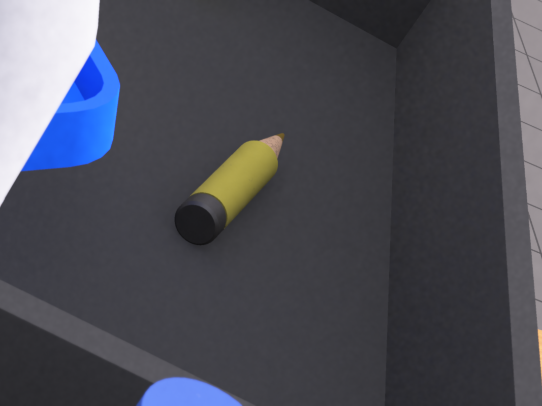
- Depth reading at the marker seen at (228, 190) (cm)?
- ~62.8 cm.
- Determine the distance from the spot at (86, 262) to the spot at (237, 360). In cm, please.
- ~5.7 cm.
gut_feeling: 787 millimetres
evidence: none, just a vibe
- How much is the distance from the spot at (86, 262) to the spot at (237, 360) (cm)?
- ~5.7 cm.
